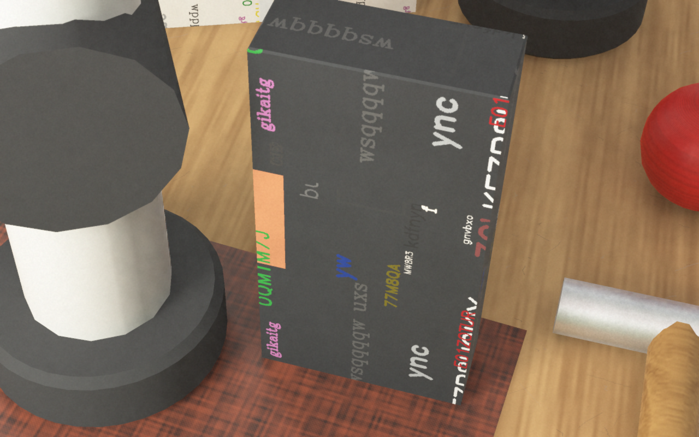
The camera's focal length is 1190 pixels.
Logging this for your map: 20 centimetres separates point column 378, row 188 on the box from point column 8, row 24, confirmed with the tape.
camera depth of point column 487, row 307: 78 centimetres
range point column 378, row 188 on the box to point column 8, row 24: 20 centimetres
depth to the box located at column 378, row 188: 61 centimetres
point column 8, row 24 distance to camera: 53 centimetres
